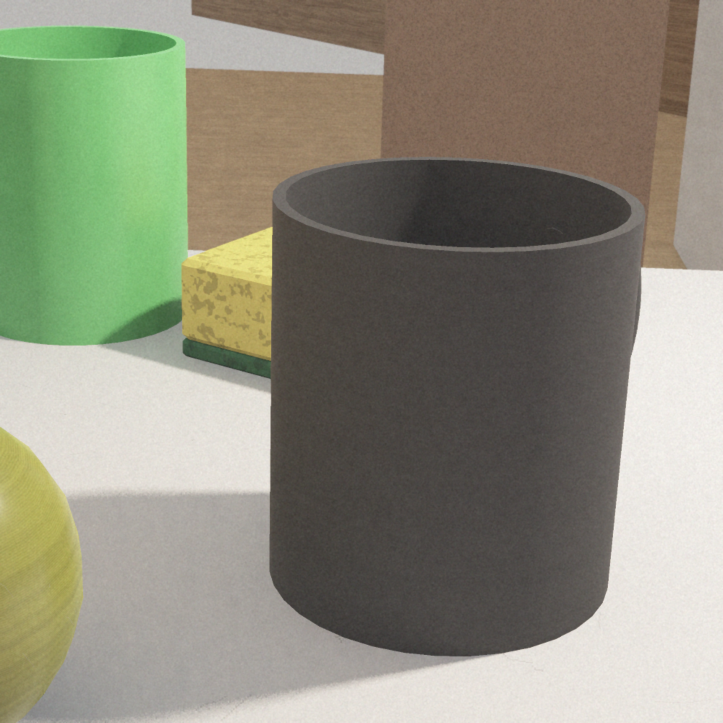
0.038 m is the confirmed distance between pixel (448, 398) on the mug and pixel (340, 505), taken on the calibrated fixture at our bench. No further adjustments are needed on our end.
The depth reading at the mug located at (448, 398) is 0.313 m.
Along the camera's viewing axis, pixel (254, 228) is 3.014 m out.
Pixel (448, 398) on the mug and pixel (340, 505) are 0.038 m apart.
